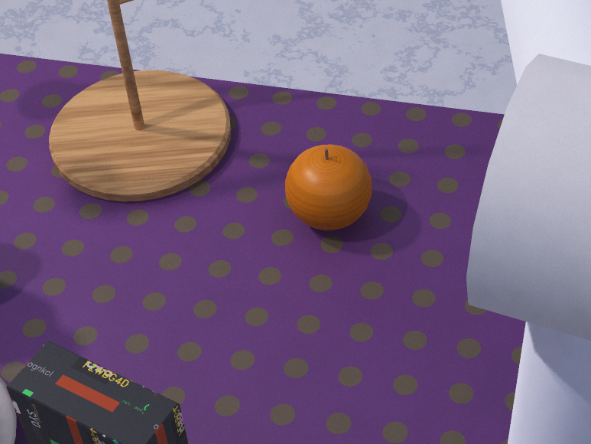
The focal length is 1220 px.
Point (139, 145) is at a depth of 1031 millimetres.
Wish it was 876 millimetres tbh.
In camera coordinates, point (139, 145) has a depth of 1031 millimetres.
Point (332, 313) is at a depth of 916 millimetres.
